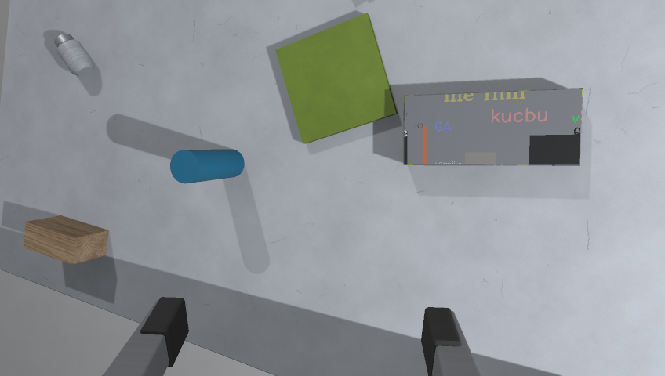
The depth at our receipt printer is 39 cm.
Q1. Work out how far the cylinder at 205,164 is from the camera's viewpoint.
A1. 38.1 cm.

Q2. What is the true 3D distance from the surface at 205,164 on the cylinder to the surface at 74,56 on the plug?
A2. 21.4 cm.

